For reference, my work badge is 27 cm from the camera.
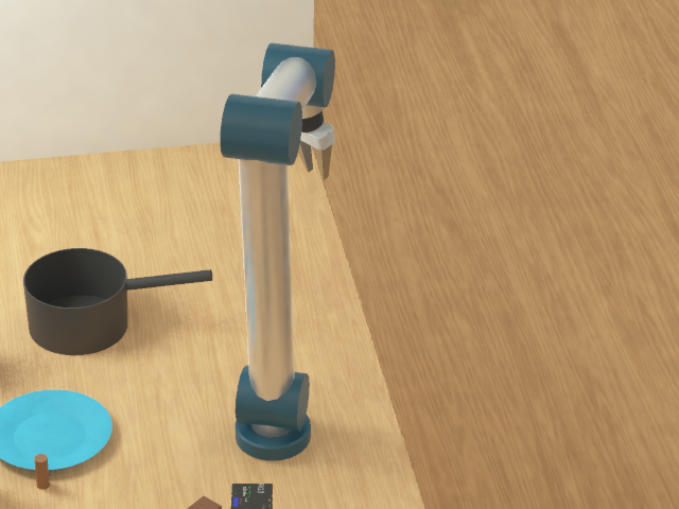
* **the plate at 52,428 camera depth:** 430 cm
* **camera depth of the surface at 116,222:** 485 cm
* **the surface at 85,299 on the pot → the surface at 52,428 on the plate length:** 40 cm
